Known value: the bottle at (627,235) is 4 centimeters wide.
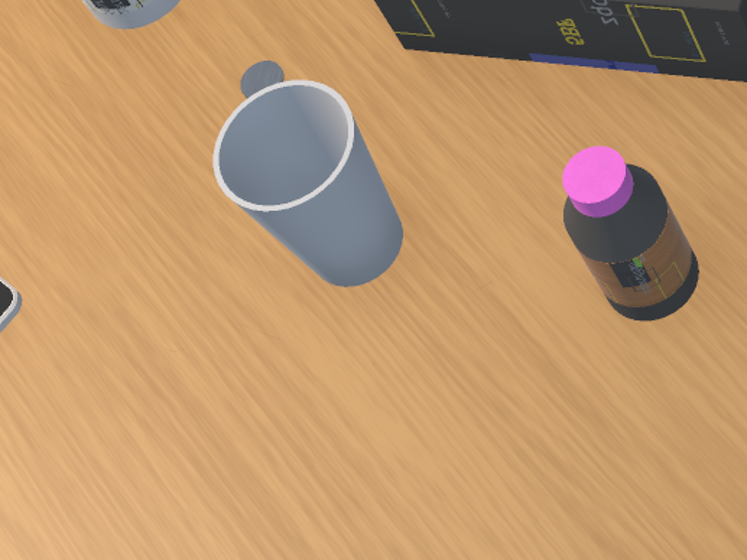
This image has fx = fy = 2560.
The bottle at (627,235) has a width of 4 centimeters.
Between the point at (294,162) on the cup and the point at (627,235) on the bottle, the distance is 18 centimeters.
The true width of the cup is 6 centimeters.
